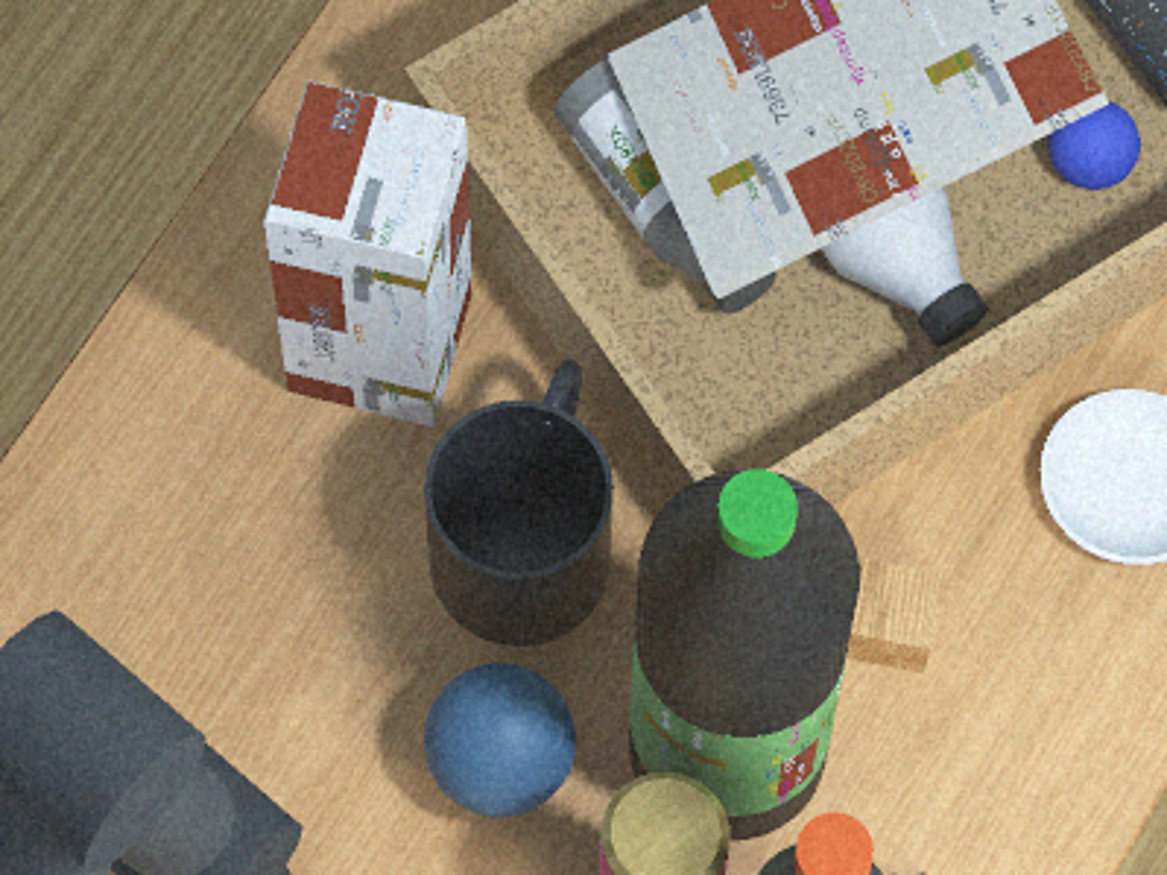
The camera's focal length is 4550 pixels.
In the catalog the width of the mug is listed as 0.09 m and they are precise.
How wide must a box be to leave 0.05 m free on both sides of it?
Going by the figure you gave, it's 0.19 m.

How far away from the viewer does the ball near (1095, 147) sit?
2.21 m from the camera.

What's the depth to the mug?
2.18 m.

